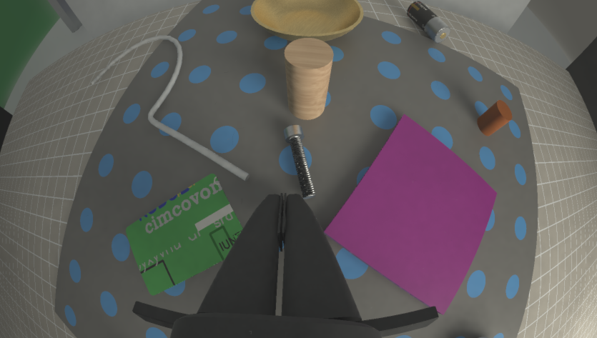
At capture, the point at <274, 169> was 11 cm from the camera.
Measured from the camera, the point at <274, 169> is 11 cm away.
